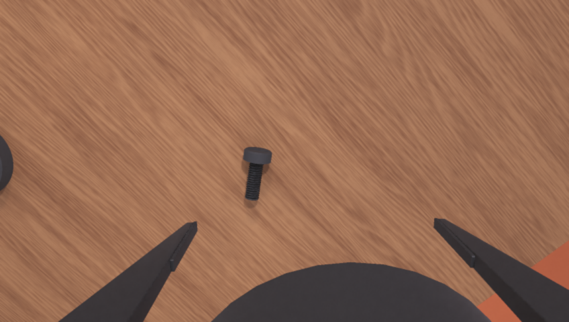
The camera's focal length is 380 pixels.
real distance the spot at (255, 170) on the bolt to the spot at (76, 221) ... 0.229 m
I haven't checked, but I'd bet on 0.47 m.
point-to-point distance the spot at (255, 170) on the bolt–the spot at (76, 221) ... 0.229 m
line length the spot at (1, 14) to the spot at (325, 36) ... 0.34 m
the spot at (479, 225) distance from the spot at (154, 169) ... 0.376 m
